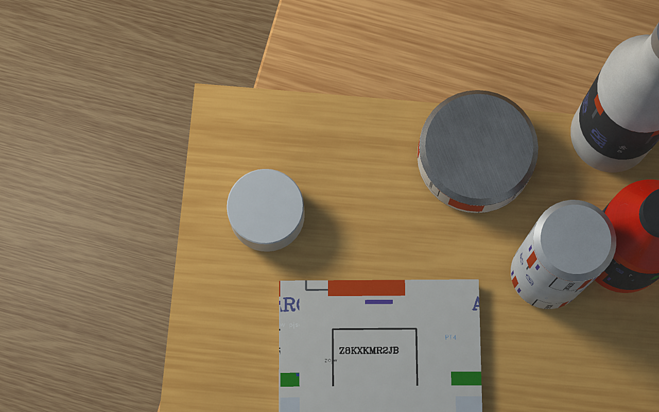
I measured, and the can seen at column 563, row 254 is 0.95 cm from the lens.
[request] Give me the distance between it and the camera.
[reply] 0.95 cm can't be right. It looks like about 0.955 m.
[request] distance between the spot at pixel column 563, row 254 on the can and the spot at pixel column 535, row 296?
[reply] roughly 0.096 m
